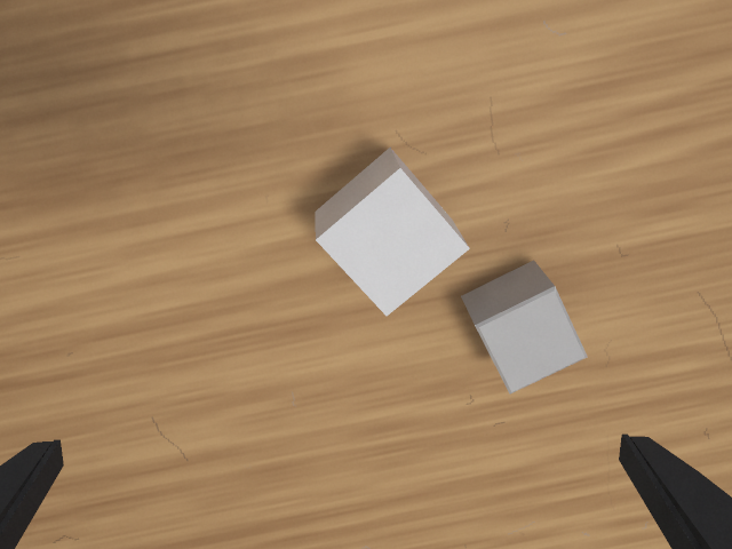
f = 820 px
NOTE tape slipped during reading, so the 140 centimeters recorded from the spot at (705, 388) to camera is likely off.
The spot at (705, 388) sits 37 centimeters from the camera.
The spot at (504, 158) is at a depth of 33 centimeters.
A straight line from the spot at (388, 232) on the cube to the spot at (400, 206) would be 1 centimeter long.
